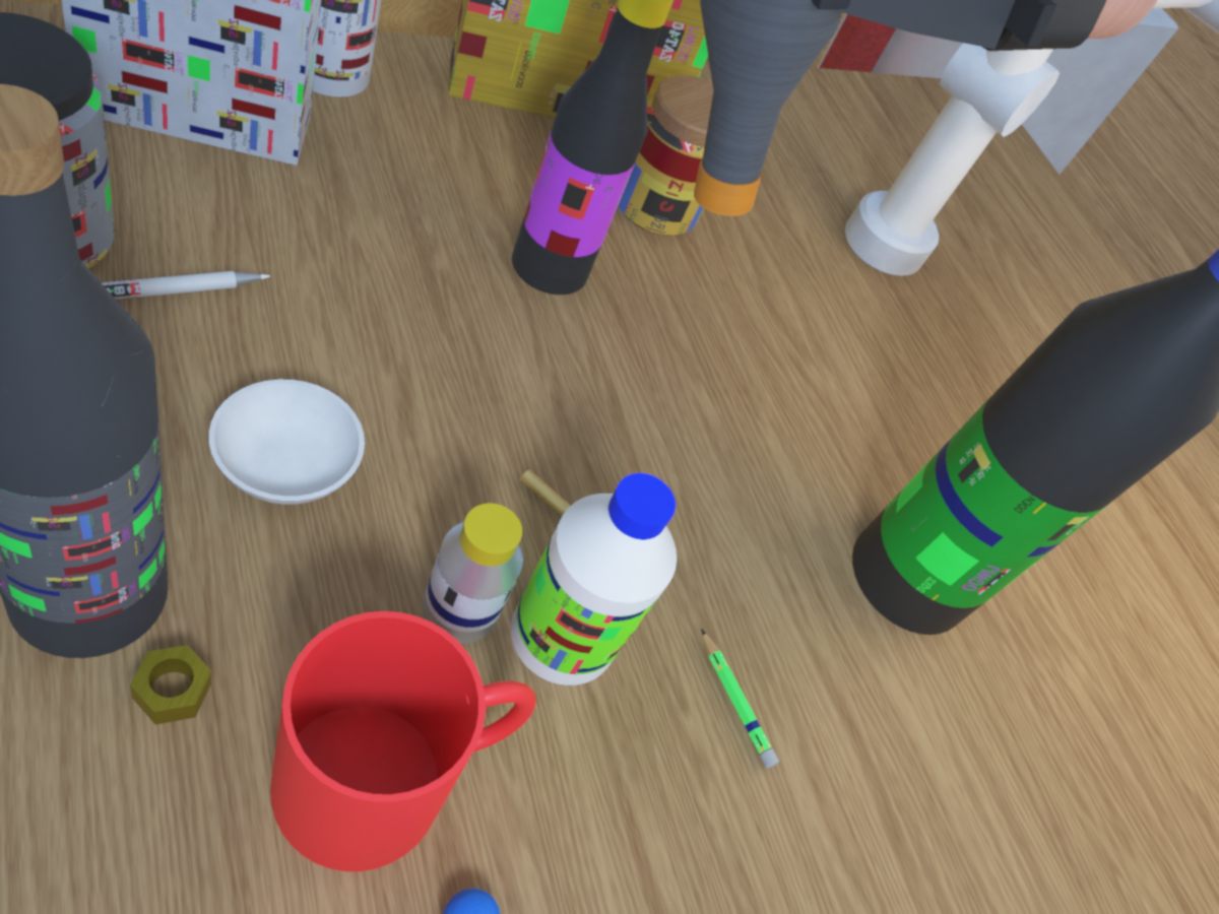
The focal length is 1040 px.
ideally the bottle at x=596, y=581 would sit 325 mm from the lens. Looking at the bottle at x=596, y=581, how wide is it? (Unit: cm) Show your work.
Distance from the camera ≈ 52.4 cm
Endpoints: (545, 550), (652, 605)
Apparent size = √((652 - 545)² + (605 - 550)²) = 120 px
True size = distance from the camera × apparent size / focal length = 52.4 × 120 / 1040 = 6.0 cm
